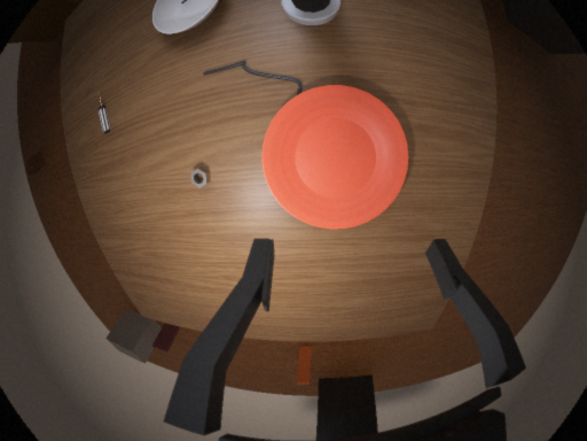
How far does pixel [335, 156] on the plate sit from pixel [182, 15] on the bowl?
~39.1 cm
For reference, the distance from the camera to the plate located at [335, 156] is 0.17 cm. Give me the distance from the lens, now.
Roughly 31.7 cm. The 0.17 cm figure must have the wrong number or unit.
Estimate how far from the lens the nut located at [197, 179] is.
~35.2 cm
